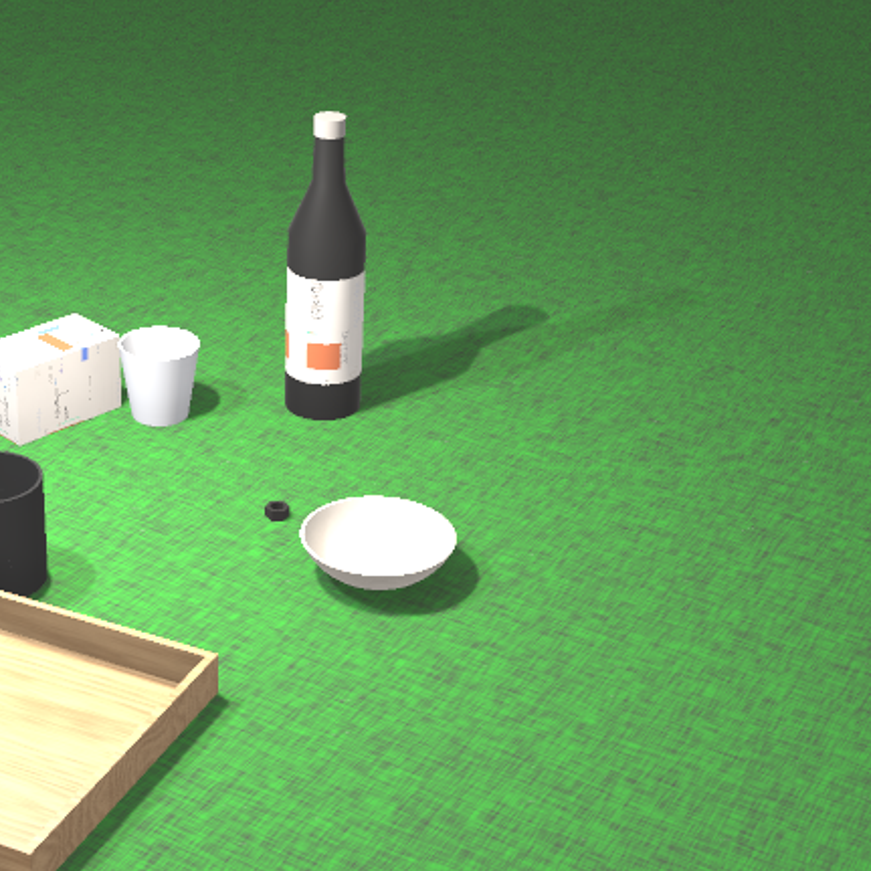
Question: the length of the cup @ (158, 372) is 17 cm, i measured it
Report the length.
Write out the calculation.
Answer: Real span ≈ 17.0 cm (your figure)
Answer: 17.0 cm
